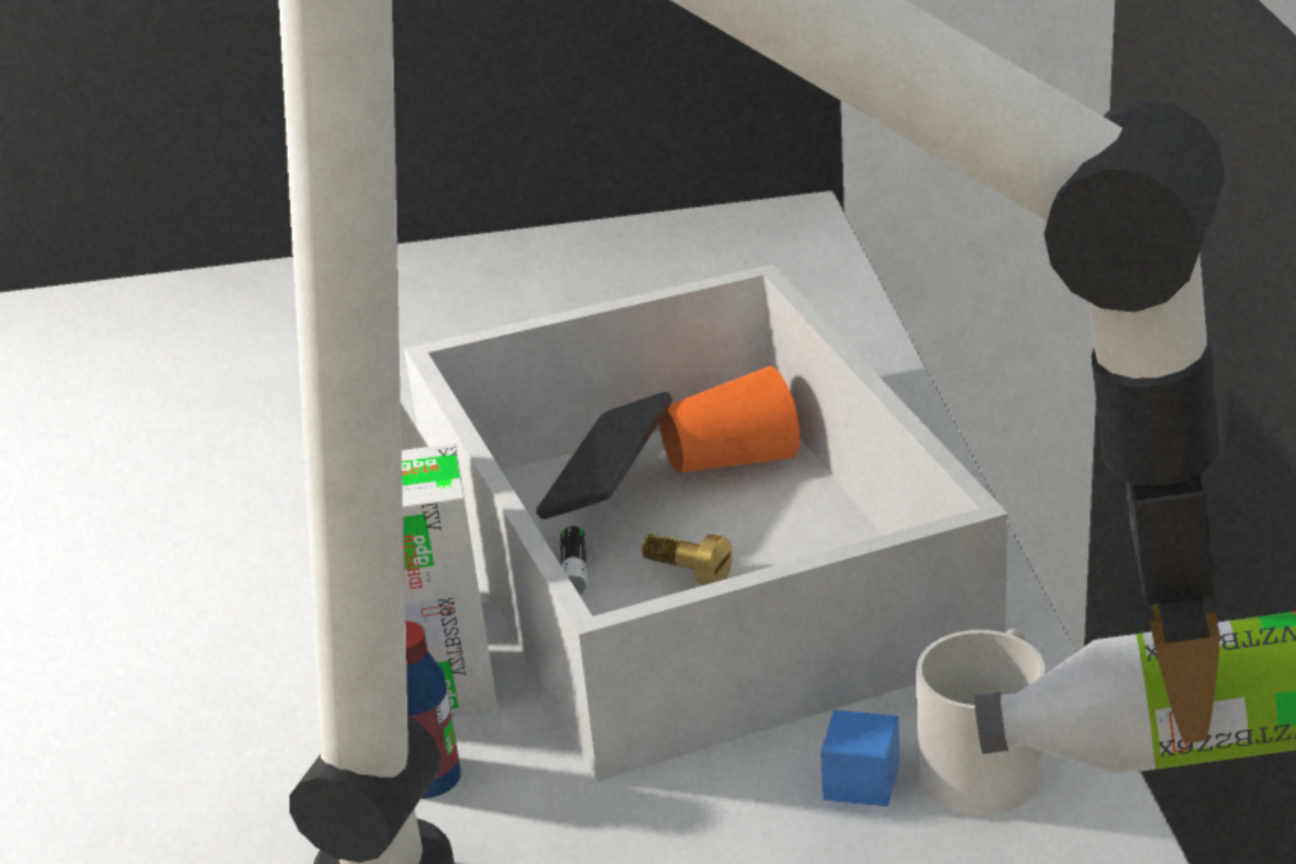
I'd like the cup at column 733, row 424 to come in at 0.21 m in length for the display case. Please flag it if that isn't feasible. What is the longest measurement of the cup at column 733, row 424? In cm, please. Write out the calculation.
Depth ~ 168.6 cm
Edge pixels: (665, 450), (794, 407)
Span in the image = sqrt((794 - 665)**2 + (450 - 407)**2) = 136 px
Focal length ~ 2200 px
Physical span = depth * span in the image / focal length = 168.6 * 136 / 2200 = 10.4 cm
